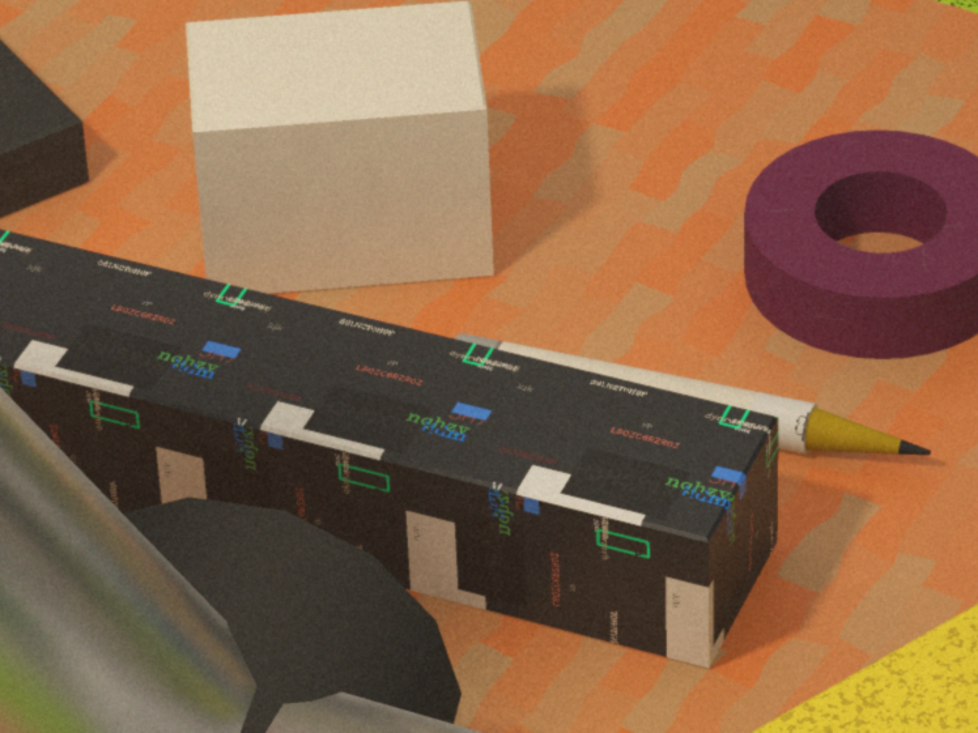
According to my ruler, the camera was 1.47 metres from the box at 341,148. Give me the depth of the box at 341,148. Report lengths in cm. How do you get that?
Depth ≈ 147.0 cm (as stated)
So the depth is 147.0 cm.
